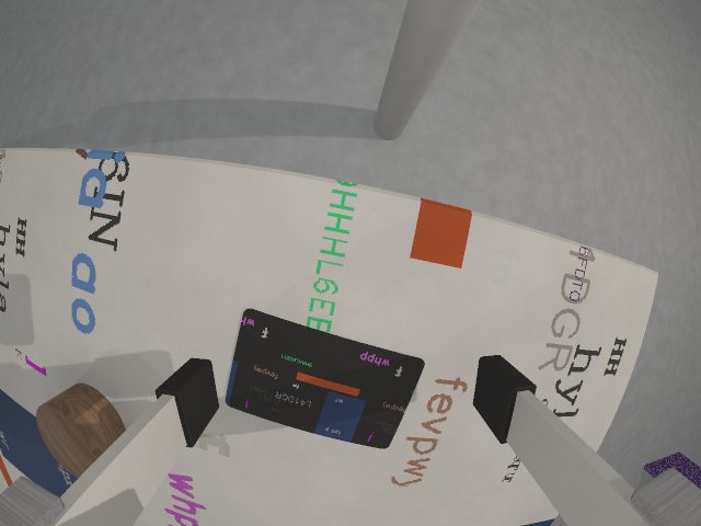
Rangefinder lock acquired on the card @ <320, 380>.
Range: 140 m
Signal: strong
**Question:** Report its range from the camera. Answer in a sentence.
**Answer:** About 139mm, going by the photo. Is 140 m a typo?

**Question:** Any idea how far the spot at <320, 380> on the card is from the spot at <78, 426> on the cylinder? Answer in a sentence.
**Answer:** My estimate is 137mm.

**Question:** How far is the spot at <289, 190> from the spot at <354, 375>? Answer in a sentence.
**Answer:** My estimate is 87mm.

